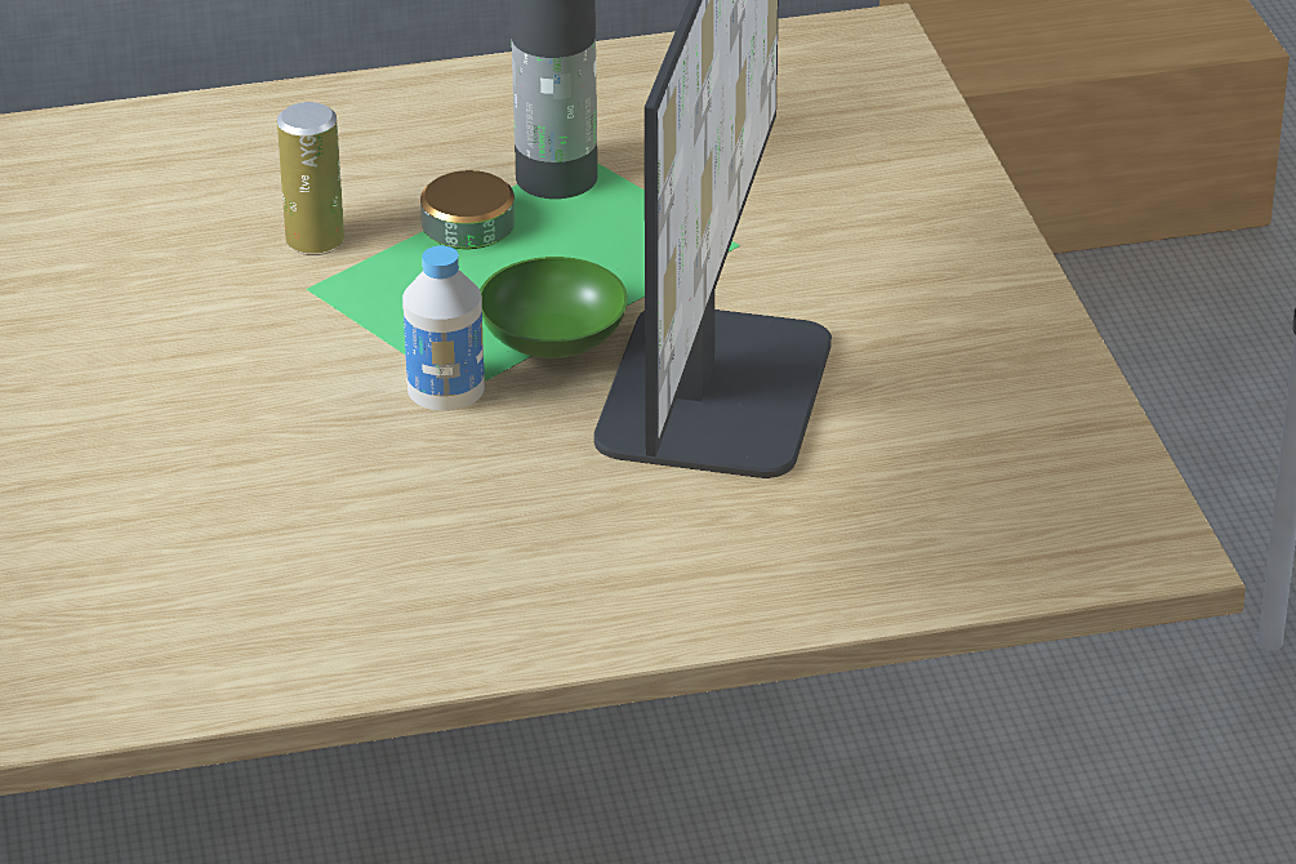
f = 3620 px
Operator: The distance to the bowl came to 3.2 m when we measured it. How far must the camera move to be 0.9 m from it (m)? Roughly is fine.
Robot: 2.3 m
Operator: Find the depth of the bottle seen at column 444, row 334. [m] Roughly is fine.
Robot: 3 m
